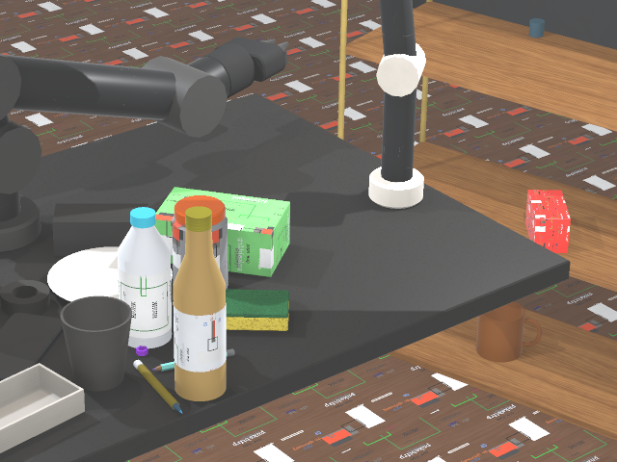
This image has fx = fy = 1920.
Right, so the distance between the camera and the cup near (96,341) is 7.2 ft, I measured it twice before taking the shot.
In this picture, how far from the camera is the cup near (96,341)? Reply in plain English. The stated value is 7.2 ft.
